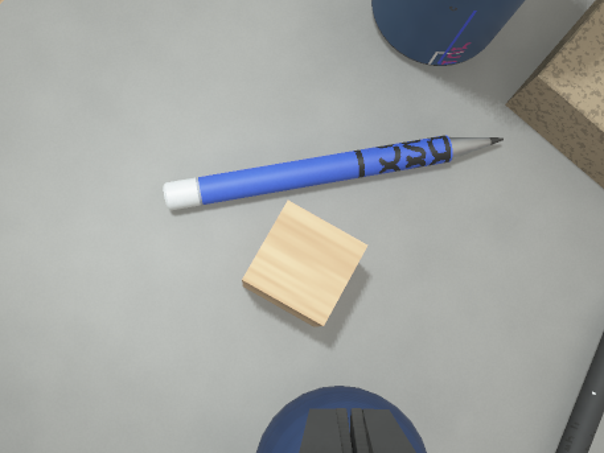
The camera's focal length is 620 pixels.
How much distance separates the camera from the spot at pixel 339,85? about 24.8 cm
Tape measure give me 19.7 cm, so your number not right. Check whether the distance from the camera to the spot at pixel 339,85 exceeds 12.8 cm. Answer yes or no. yes
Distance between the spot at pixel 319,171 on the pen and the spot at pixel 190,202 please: about 3.9 cm
